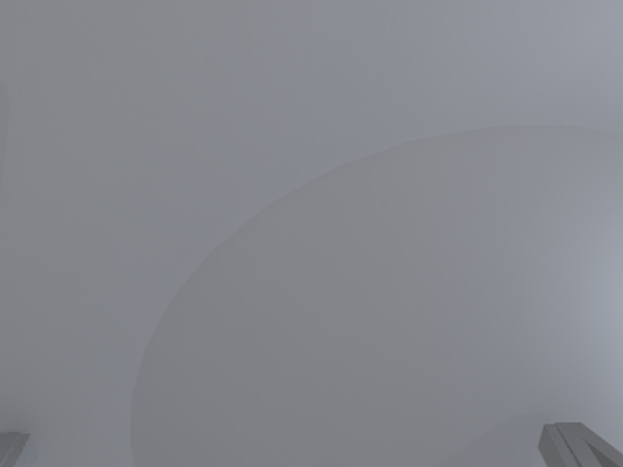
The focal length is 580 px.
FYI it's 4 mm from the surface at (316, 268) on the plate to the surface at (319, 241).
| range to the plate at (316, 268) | 78 mm. |
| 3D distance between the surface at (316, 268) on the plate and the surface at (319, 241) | 4 mm. |
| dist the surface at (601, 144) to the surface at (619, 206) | 9 mm. |
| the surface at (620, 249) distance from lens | 77 mm. |
